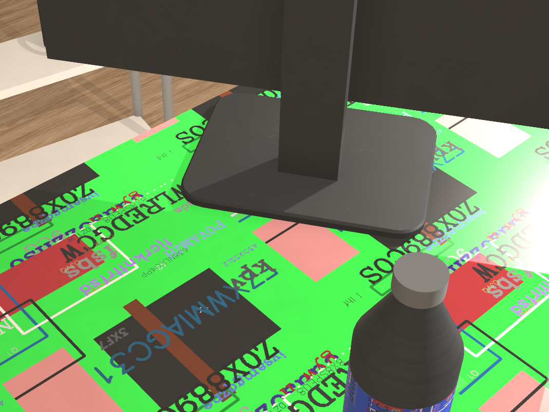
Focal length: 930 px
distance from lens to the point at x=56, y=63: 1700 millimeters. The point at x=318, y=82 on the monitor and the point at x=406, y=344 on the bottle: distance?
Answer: Approx. 321 millimeters
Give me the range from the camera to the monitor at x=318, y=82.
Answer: Approx. 771 millimeters
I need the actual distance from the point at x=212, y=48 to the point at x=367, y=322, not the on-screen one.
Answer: Approx. 357 millimeters
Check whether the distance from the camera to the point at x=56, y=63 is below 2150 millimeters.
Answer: Yes
